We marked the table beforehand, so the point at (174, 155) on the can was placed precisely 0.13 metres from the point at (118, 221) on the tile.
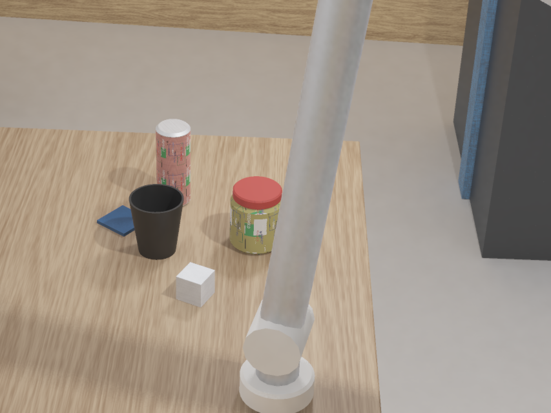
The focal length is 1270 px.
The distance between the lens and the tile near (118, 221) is 1.92 metres.
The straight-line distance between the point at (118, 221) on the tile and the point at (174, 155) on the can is 0.13 metres.
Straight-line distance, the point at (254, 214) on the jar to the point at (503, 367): 1.25 metres.
